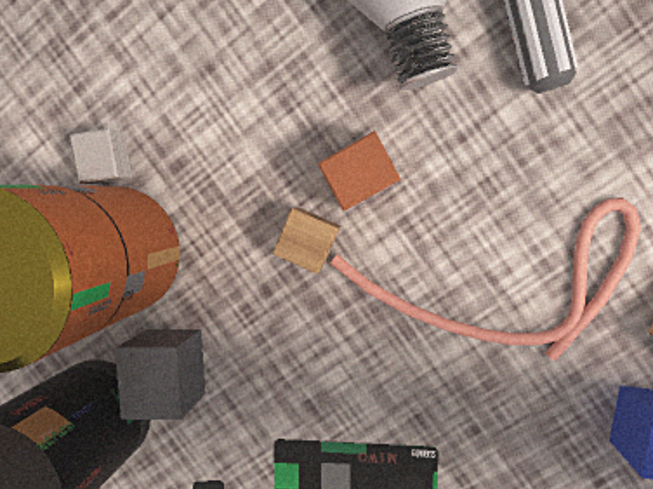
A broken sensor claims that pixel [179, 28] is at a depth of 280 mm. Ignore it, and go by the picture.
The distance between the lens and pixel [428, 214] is 310 mm.
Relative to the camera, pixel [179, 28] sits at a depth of 314 mm.
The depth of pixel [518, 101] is 302 mm.
